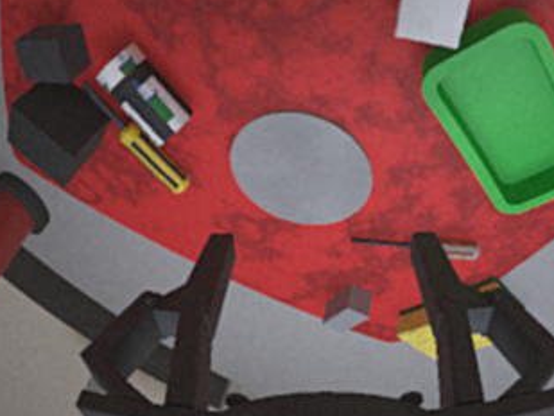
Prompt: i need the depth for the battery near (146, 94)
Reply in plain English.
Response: The camera sees the battery near (146, 94) at a depth of 230mm.

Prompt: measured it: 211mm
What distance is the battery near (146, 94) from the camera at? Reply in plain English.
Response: Along the camera's viewing axis, the battery near (146, 94) is 211mm out.

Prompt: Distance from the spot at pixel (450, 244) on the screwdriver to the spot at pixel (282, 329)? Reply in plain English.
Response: In the real scene, the spot at pixel (450, 244) on the screwdriver and the spot at pixel (282, 329) are separated by 232mm, point to point.

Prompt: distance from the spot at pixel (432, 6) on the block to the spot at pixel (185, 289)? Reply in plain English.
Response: The distance from the spot at pixel (432, 6) on the block to the spot at pixel (185, 289) is 136mm.

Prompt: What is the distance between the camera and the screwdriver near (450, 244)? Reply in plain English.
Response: In camera coordinates, the screwdriver near (450, 244) has a depth of 253mm.

